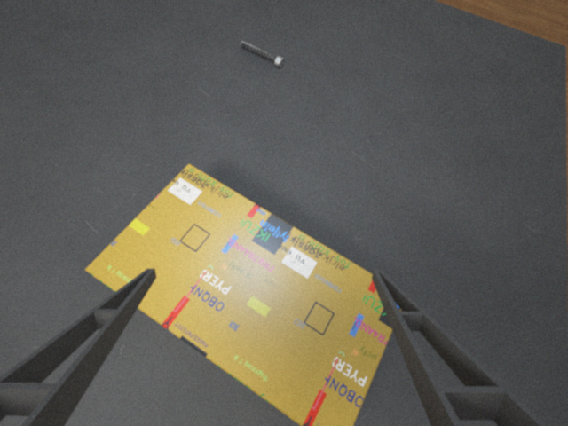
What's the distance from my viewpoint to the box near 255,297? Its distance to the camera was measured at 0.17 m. 0.17 m
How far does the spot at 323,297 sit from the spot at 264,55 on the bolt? approx. 0.24 m
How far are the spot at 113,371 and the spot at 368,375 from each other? approx. 0.14 m
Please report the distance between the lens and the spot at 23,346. approx. 0.18 m
